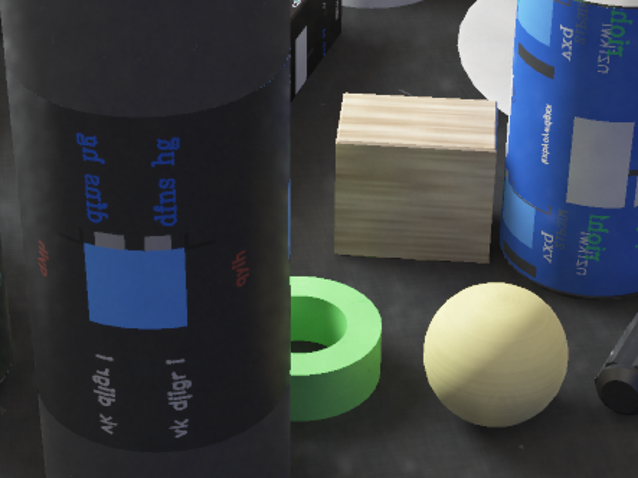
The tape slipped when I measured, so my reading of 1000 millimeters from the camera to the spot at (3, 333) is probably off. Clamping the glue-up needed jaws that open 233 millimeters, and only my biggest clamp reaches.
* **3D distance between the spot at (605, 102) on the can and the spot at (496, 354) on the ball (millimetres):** 97
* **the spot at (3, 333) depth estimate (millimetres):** 609
